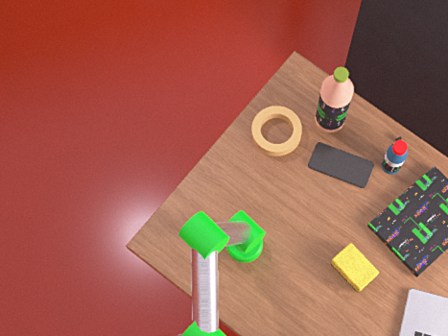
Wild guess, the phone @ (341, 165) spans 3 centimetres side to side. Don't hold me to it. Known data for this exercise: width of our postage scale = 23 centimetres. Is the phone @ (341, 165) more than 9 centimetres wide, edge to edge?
No.
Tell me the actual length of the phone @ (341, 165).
About 14 centimetres.
